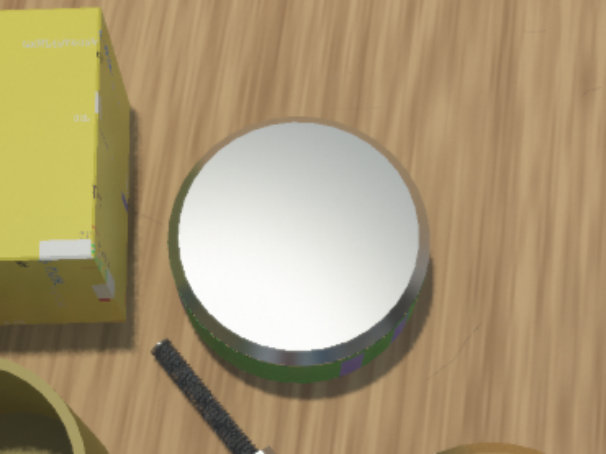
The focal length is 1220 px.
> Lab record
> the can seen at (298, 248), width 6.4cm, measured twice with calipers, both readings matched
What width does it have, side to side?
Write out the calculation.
Real size ≈ 6.4 cm (given)
Answer: 6.4 cm
